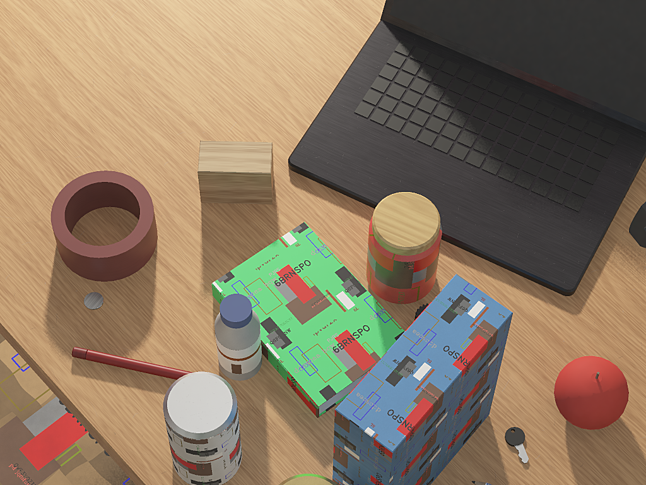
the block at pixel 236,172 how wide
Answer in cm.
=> 8 cm.
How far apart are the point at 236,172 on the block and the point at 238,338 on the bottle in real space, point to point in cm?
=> 20 cm.
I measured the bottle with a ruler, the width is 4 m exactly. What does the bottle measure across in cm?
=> About 4 cm, going by the photo. Is 4 m a typo?
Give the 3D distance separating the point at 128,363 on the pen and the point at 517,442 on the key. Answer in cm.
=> 39 cm.
